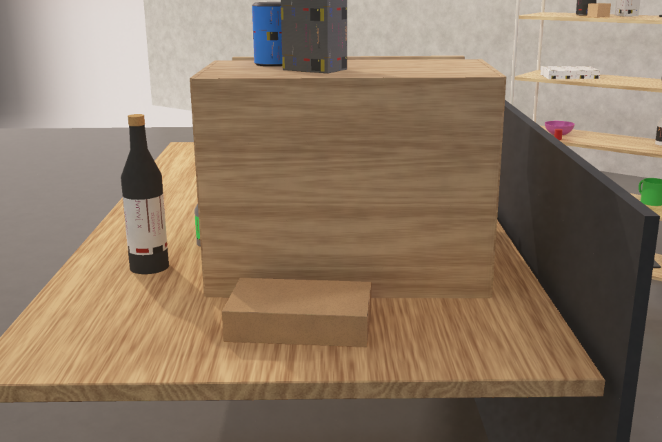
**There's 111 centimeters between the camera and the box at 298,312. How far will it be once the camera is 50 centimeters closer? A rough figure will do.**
That would be 61 centimeters.

